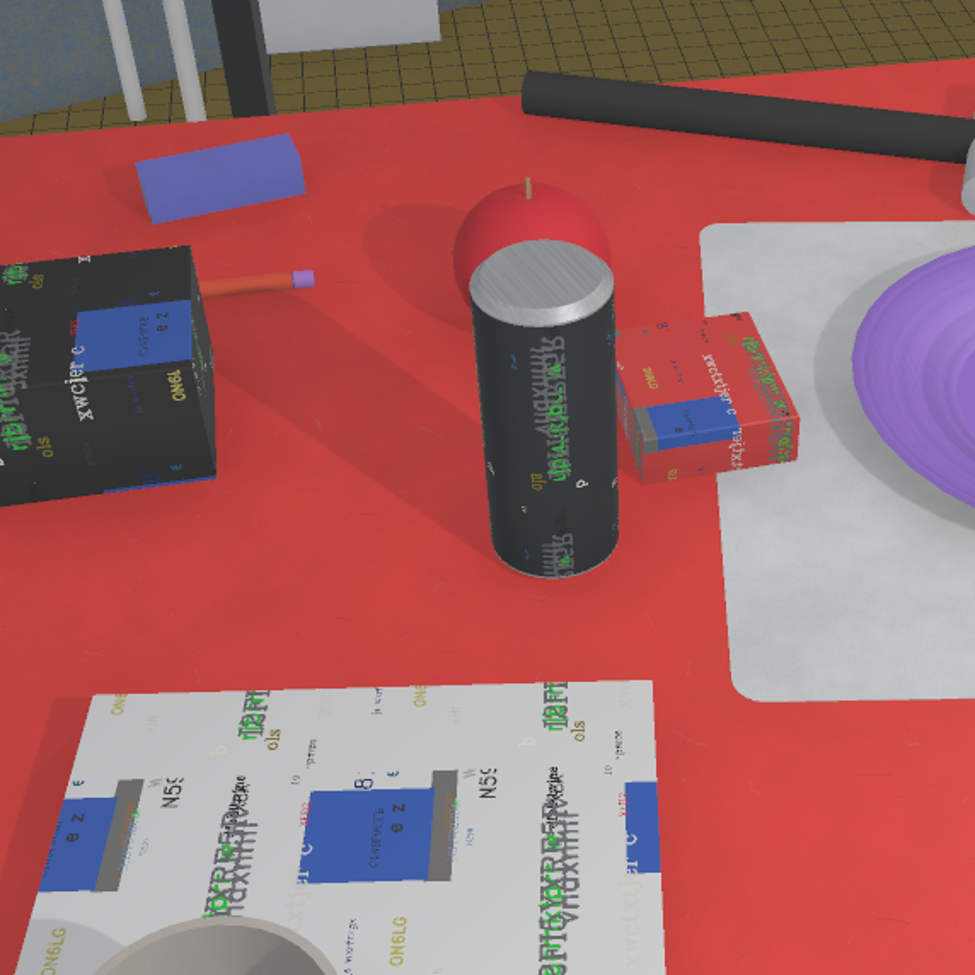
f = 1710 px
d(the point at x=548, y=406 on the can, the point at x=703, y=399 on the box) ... 127mm
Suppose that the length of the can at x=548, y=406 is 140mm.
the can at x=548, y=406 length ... 140mm
